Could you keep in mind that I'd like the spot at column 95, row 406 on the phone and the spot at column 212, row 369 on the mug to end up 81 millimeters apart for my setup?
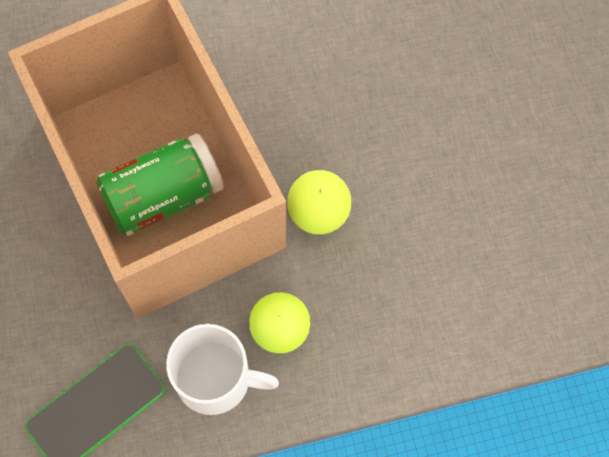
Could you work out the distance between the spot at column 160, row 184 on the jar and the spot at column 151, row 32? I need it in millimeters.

190

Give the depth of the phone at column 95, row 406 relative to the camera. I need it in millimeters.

1204

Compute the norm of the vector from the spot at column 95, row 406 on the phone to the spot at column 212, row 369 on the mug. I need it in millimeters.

141

